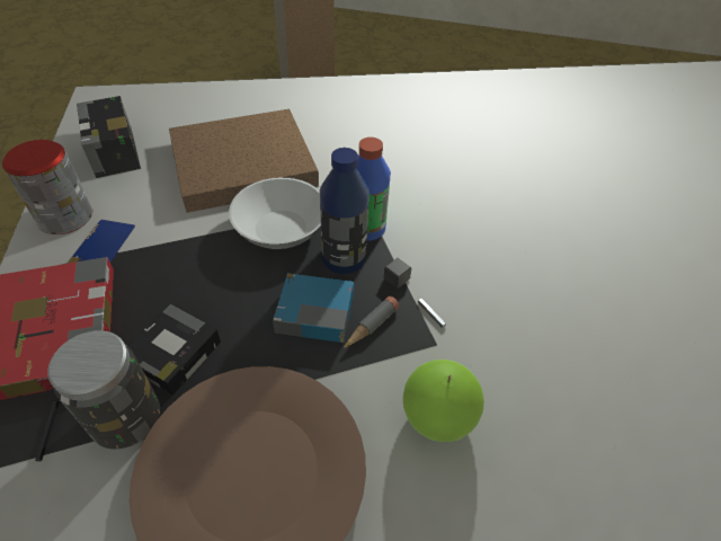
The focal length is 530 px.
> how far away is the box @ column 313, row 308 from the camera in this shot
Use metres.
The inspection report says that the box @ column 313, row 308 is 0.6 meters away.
0.6 meters
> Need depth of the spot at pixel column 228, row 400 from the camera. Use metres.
approx. 0.54 meters
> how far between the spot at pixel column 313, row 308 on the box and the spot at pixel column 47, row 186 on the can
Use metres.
approx. 0.36 meters
